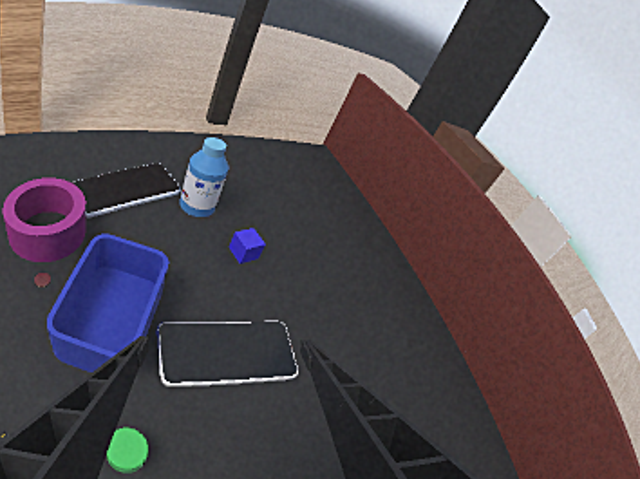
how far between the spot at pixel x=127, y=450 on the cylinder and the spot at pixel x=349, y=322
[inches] The distance is about 13.3 inches.
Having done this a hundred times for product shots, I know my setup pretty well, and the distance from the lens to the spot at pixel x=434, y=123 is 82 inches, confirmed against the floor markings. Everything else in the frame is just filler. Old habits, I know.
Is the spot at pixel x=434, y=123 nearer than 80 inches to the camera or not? No.
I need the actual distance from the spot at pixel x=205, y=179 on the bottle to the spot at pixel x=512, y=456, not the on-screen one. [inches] 26.1 inches
